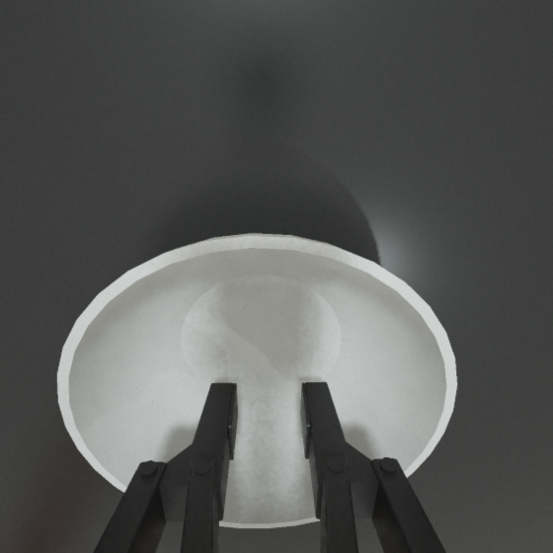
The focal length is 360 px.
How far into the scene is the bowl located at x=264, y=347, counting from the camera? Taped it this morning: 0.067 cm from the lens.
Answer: 0.067 cm can't be right. It looks like about 14.3 cm.
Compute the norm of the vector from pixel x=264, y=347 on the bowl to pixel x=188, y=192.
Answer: About 6.6 cm, straight-line.
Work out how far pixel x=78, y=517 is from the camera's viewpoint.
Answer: Pixel x=78, y=517 sits about 19.8 cm away.
